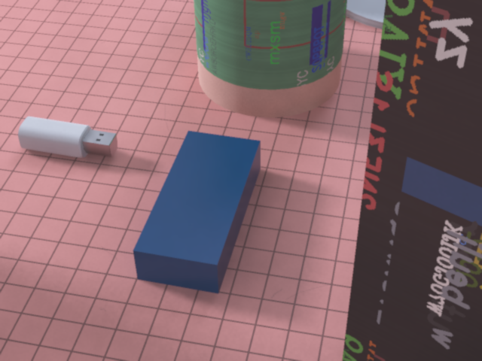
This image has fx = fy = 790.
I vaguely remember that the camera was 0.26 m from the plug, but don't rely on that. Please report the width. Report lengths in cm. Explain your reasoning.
Distance from the camera ≈ 32.7 cm
Edge pixels: (65, 155), (70, 122)
Size in pixels = √((70 - 65)² + (155 - 122)²) = 33 px
Actual size = distance from the camera × size in pixels / focal length = 32.7 × 33 / 790 = 1.4 cm
